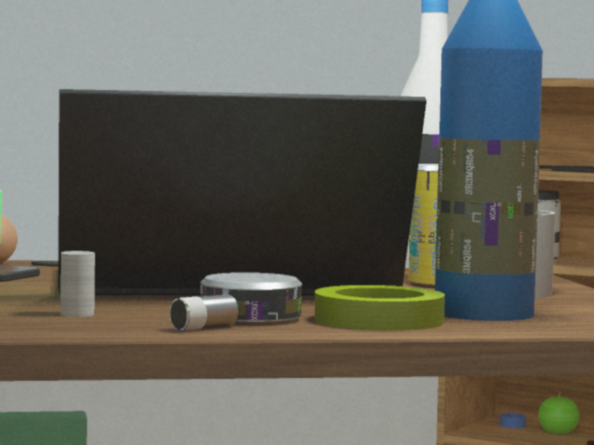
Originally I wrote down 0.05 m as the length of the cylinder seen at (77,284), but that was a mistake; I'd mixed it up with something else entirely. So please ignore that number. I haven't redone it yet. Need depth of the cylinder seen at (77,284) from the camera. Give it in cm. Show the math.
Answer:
Physical size ≈ 5.5 cm
Edge pixels: (77, 316), (78, 251)
Apparent size = √((78 - 77)² + (316 - 251)²) = 65 px
Focal length ≈ 1630 px
Depth = focal length · physical size / apparent size = 1630 · 5.5 / 65 = 137.9 cm
